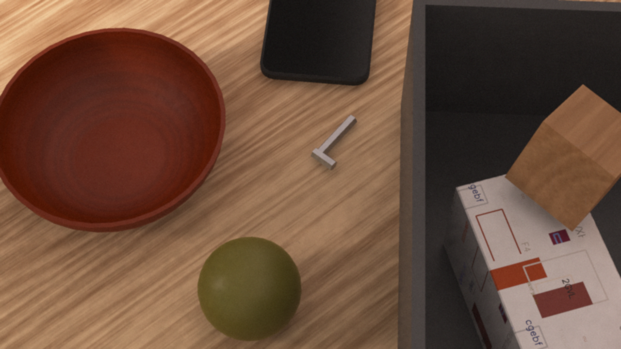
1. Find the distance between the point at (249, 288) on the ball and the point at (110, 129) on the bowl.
18.4cm.
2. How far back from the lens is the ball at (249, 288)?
61cm.
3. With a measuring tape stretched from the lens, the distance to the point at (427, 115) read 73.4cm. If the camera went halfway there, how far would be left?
36.7cm.
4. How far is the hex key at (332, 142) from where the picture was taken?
72cm.
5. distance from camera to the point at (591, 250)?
59.8cm.
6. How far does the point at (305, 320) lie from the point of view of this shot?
66.5cm.
